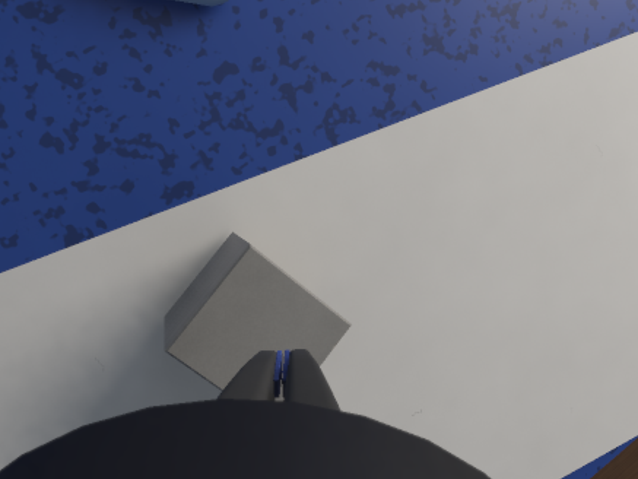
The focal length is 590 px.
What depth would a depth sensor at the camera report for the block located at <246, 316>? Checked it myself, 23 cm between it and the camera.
23 cm
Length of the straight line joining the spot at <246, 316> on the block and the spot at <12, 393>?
12.6 cm
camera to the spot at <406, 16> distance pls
30.5 cm
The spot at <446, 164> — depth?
31.6 cm
